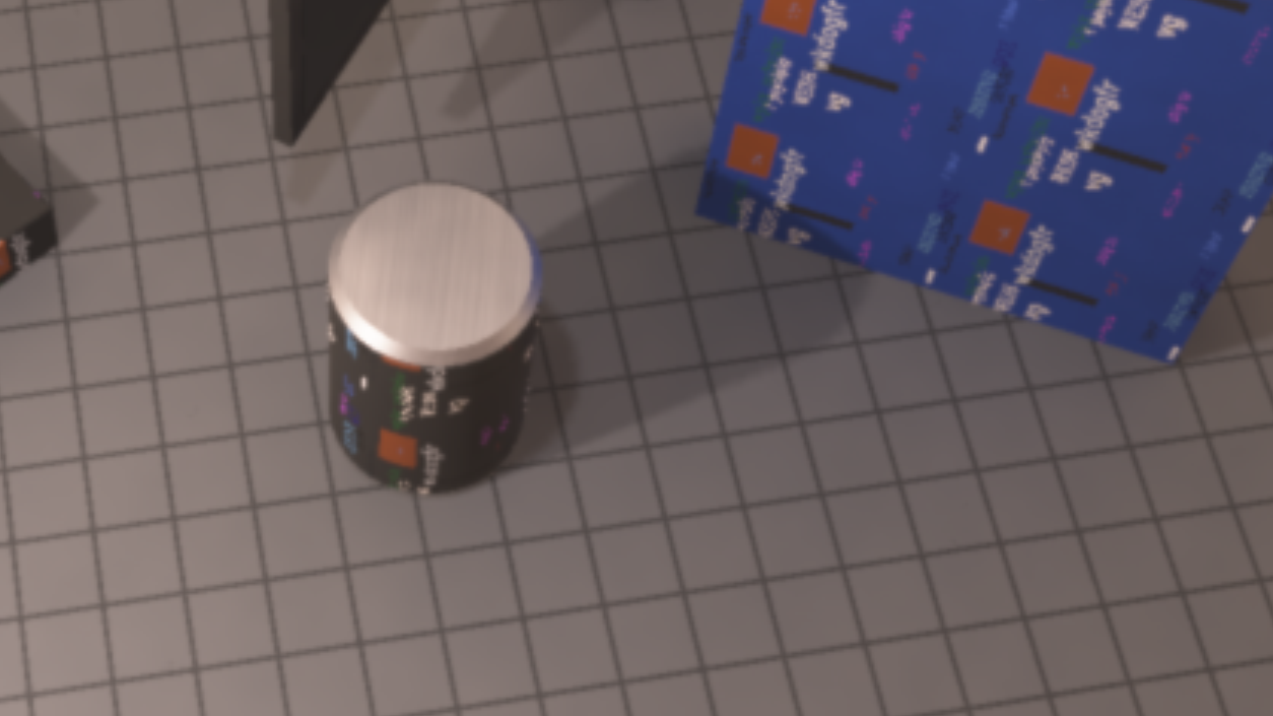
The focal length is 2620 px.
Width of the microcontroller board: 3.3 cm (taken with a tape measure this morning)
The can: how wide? Something like 7 cm.
